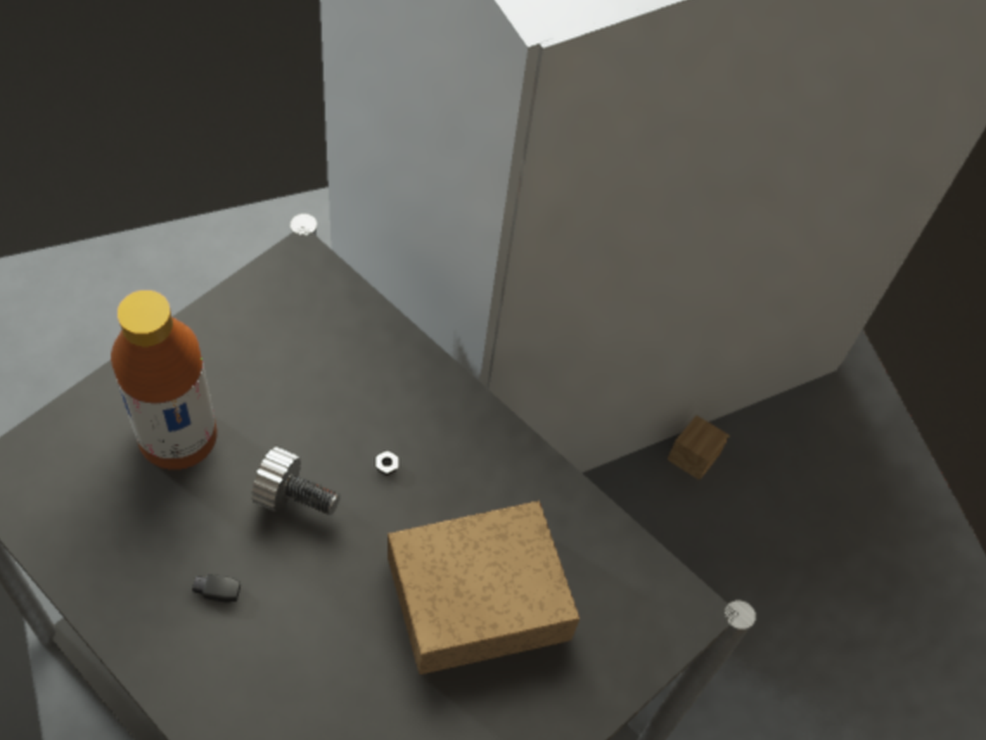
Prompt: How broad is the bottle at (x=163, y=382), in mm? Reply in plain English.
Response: The physical width of the bottle at (x=163, y=382) comes out to 52 millimeters.

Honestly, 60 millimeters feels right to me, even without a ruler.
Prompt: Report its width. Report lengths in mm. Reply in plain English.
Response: Measured across, the bottle at (x=163, y=382) comes to 52 millimeters.

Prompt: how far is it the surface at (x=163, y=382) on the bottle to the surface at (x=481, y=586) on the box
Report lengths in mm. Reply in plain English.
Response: Between the surface at (x=163, y=382) on the bottle and the surface at (x=481, y=586) on the box, the distance is 224 millimeters.

